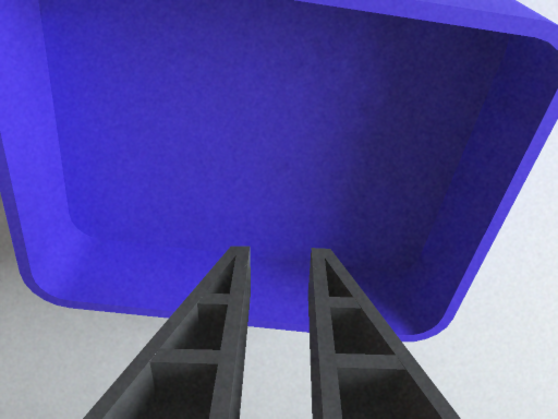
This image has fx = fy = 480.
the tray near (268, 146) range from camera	17.5 centimetres.
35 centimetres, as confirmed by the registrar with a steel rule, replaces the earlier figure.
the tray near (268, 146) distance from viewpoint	35 centimetres.
